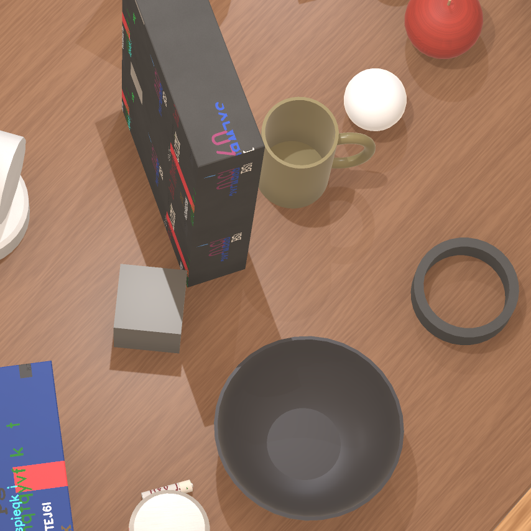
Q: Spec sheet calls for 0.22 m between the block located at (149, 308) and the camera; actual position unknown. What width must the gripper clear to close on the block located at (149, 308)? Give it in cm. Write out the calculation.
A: Distance from the camera ≈ 202.6 cm
Edge pixels: (115, 305), (183, 311)
Size in the image = √((183 − 115)² + (311 − 305)²) = 68 px
Focal length ≈ 2340 px
True size = distance from the camera × size in the image / focal length = 202.6 × 68 / 2340 = 5.9 cm
